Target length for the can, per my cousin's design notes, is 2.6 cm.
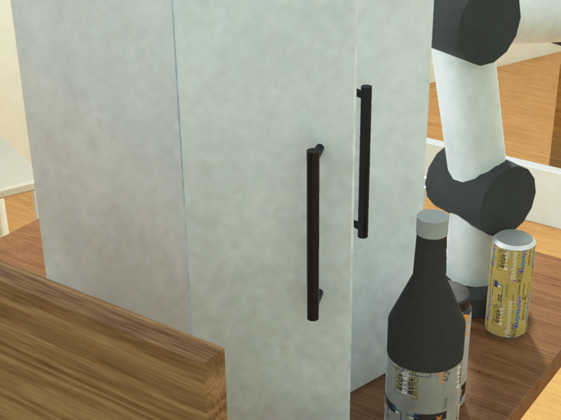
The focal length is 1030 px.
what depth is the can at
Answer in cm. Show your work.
True size ~ 14.0 cm
Edge pixels: (504, 338), (515, 229)
Size in the image = sqrt((515 - 504)**2 + (338 - 229)**2) = 110 px
Depth = focal length * true size / size in the image = 1030 * 14.0 / 110 = 131.1 cm
